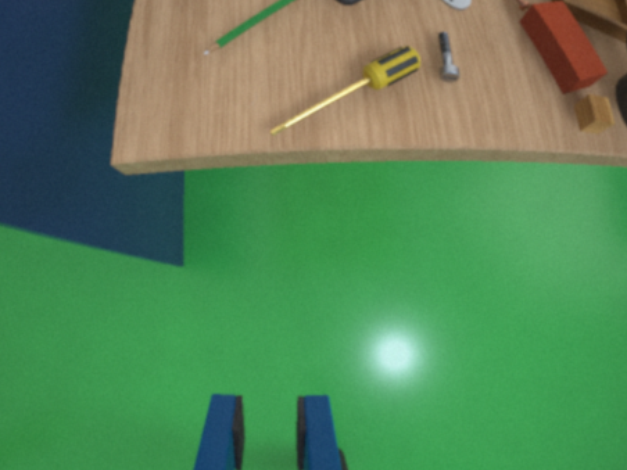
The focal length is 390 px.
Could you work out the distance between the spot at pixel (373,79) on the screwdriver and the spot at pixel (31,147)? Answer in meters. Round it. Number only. 0.46
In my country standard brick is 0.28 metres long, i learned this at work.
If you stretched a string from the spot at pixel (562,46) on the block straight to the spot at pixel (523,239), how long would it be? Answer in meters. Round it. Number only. 1.1
